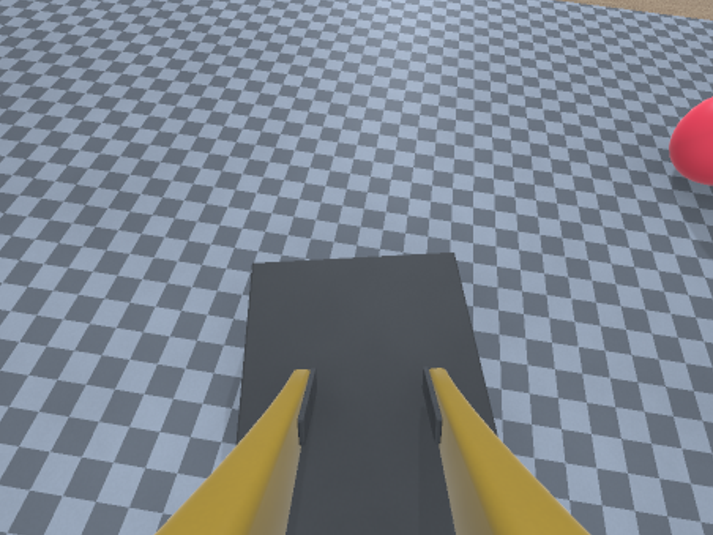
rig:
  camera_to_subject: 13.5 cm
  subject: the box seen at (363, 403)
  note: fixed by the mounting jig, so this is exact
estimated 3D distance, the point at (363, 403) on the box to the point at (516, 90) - 27.8 cm
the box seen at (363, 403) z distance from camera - 13.5 cm
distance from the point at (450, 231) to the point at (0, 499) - 24 cm
